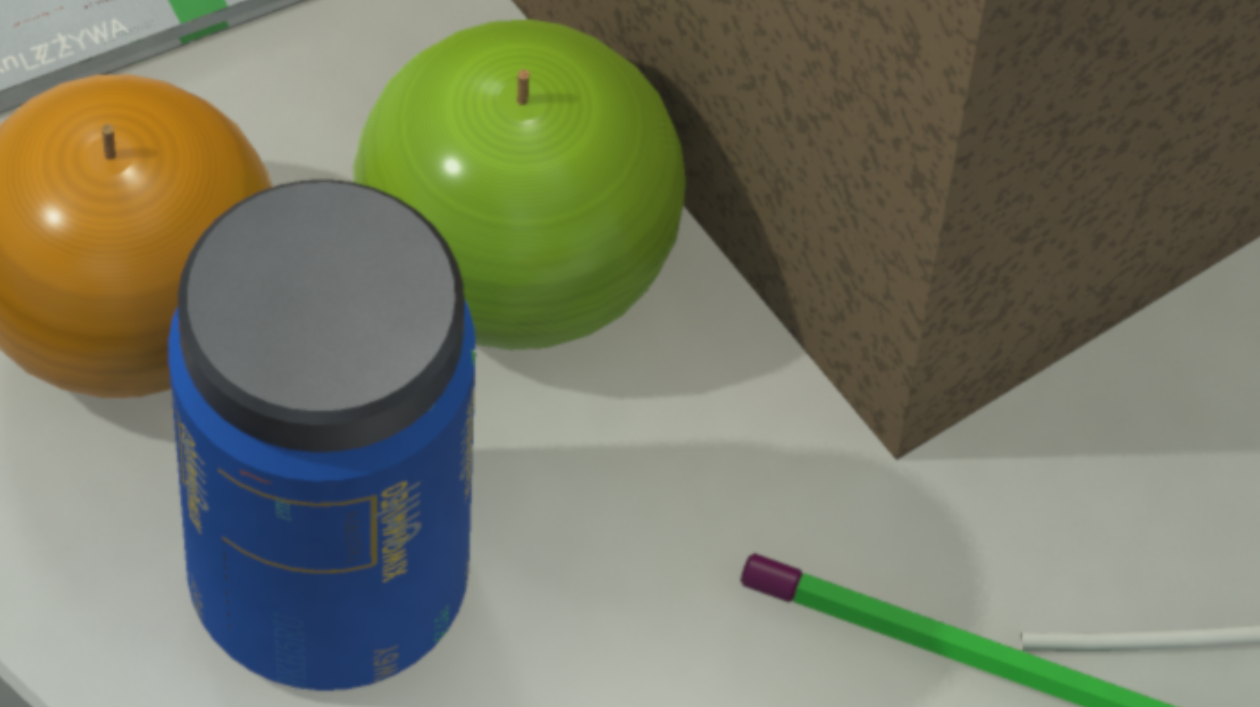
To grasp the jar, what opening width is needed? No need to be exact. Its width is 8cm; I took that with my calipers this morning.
8cm

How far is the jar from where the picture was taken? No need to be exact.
~120cm

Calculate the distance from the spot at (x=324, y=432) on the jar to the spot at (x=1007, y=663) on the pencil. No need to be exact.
~24cm

